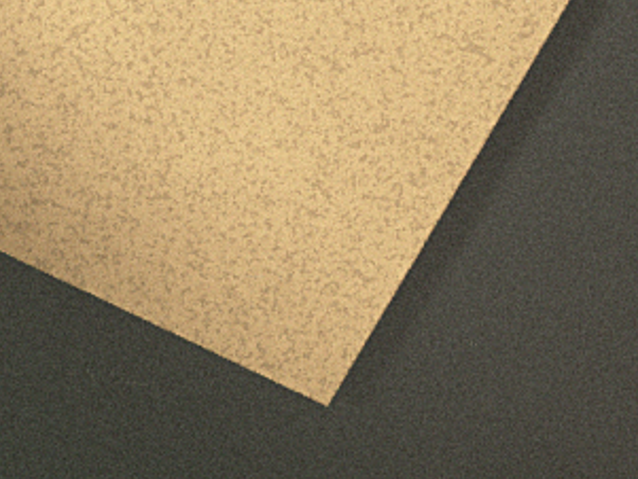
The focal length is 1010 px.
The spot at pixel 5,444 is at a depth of 43.6 centimetres.
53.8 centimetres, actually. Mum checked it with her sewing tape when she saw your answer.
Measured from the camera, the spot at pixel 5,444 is 53.8 centimetres away.
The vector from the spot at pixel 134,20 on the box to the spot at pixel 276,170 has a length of 8.7 centimetres.
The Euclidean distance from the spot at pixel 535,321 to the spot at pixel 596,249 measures 4.7 centimetres.
